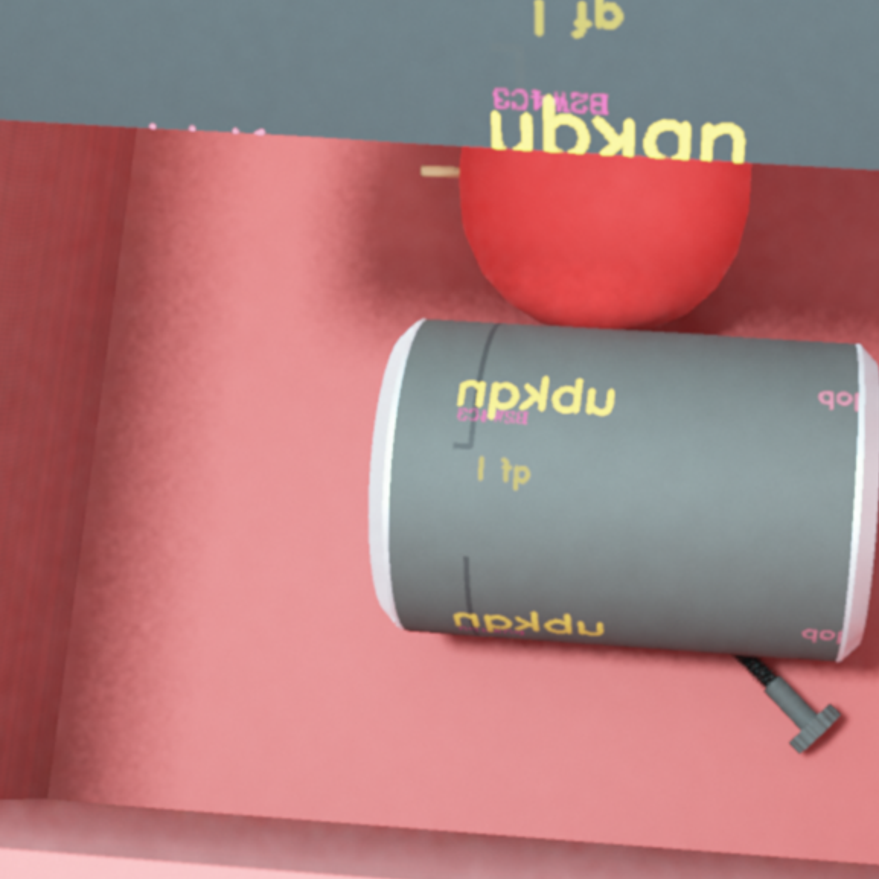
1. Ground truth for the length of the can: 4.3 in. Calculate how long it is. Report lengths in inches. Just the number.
4.3
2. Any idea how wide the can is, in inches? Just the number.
2.8
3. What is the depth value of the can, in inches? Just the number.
14.2
